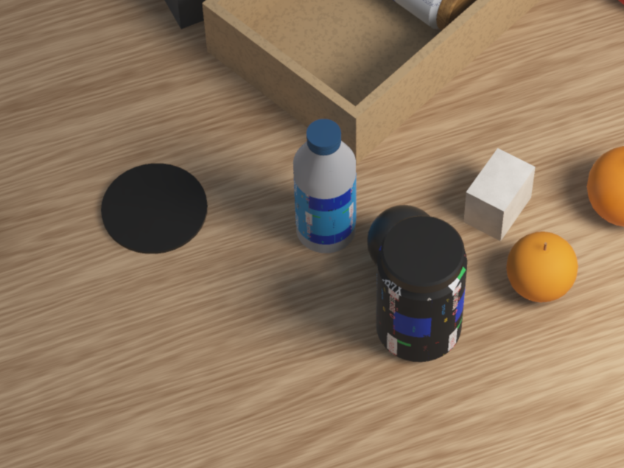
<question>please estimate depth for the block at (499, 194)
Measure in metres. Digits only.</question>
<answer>1.8</answer>
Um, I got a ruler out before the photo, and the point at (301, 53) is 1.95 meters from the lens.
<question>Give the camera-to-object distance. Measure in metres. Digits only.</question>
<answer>1.95</answer>
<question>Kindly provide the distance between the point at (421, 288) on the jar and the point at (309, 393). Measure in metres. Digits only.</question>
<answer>0.16</answer>
